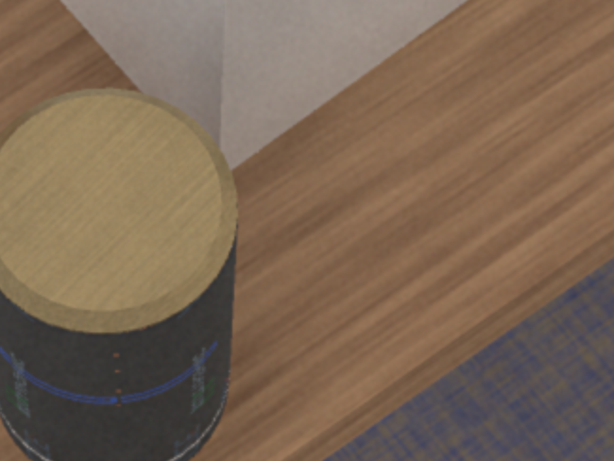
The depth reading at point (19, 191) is 29.1 inches.
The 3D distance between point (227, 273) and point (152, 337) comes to 1 inch.
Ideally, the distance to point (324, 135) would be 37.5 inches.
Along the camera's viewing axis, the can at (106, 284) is 28.7 inches out.
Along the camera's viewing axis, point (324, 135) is 34.8 inches out.
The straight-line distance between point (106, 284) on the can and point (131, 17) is 5.6 inches.
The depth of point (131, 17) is 33.5 inches.
